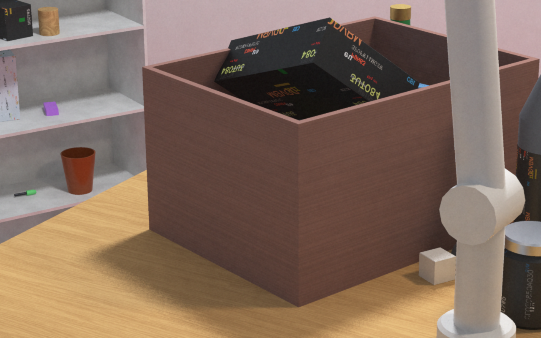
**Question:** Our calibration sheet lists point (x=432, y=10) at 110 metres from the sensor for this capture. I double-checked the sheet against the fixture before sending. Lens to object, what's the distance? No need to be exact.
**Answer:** It looks closer to 4.1 metres, so I'd double-check that 110 metres.

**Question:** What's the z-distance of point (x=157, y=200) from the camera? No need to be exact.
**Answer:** 1.7 metres

